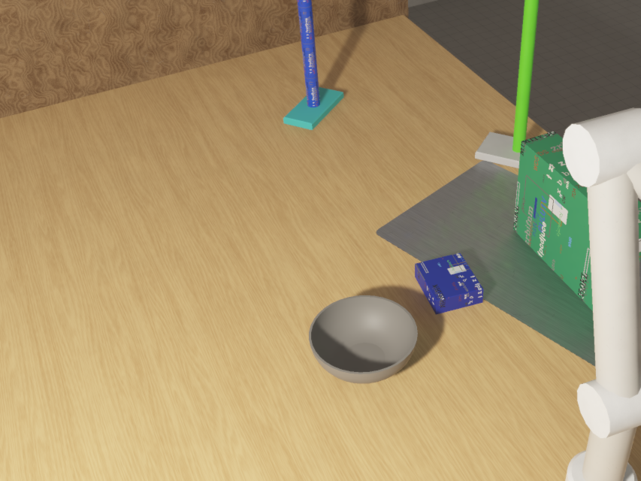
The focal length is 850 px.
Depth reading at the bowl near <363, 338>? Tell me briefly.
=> The camera is separated from the bowl near <363, 338> by 114.4 cm.
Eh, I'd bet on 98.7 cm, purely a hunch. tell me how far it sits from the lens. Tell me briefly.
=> The distance from the camera to the bowl near <363, 338> is 114.4 cm.
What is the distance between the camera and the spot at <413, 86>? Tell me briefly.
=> The camera is separated from the spot at <413, 86> by 165.9 cm.
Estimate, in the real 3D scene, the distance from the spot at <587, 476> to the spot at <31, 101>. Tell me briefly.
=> Taking depth into account, the spot at <587, 476> and the spot at <31, 101> are 126.7 cm apart.
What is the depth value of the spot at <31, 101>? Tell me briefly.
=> The camera sees the spot at <31, 101> at a depth of 168.3 cm.
